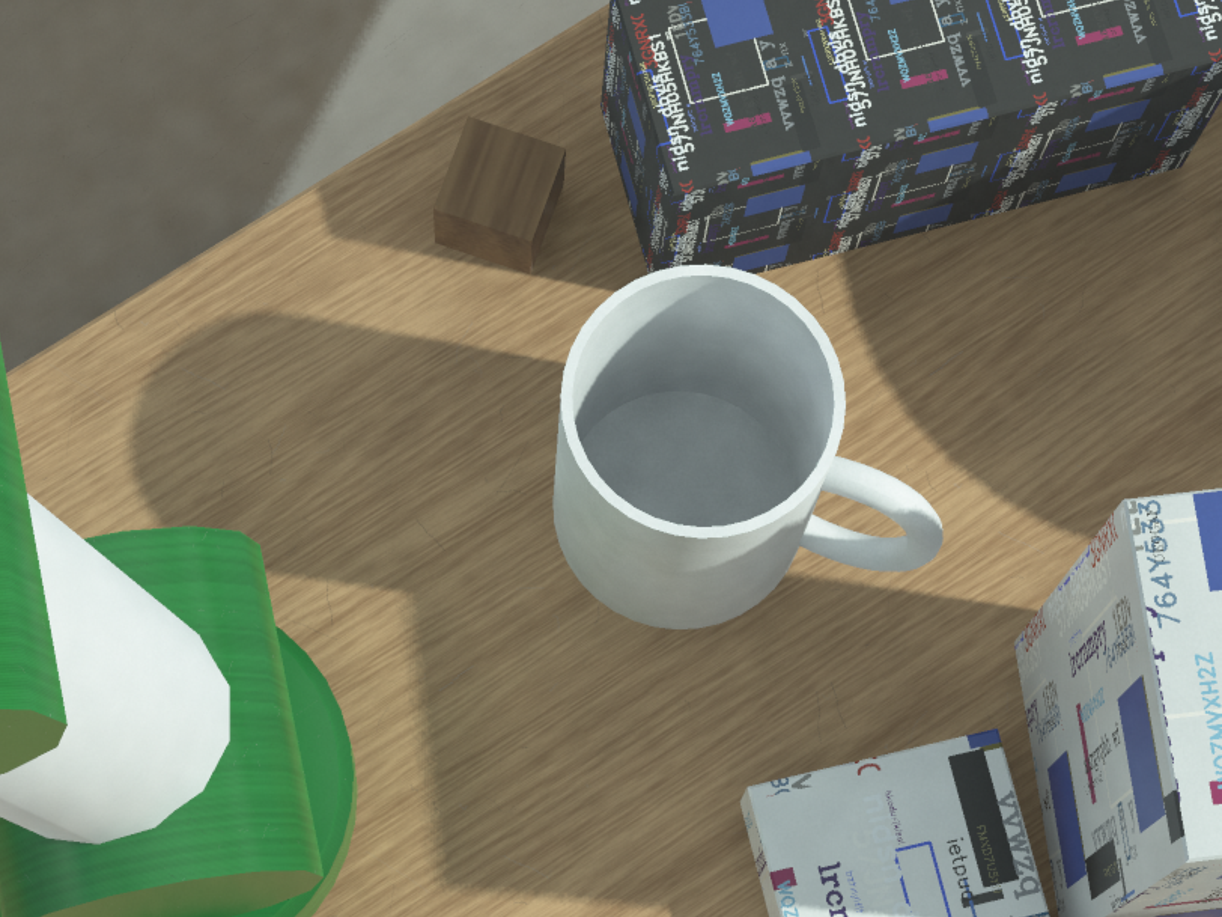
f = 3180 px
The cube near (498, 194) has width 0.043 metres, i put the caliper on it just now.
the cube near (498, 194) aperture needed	0.043 metres.
